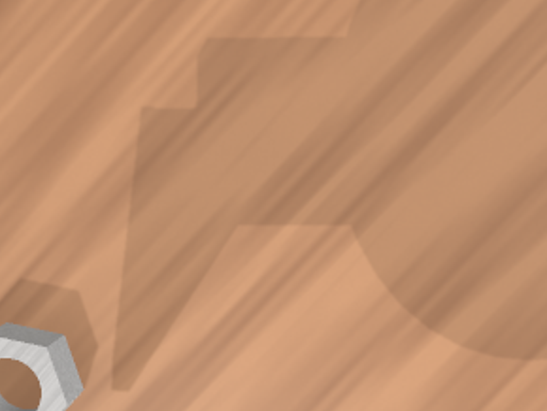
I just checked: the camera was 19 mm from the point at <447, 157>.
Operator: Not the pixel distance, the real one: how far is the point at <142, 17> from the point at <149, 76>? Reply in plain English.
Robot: My estimate is 1 centimetre.
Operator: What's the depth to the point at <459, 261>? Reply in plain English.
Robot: Maybe 19 centimetres.
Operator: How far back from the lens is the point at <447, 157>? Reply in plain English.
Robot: 19 mm can't be right. It looks like about 19 centimetres.
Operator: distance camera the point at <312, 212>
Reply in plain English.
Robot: Looks like 19 centimetres.
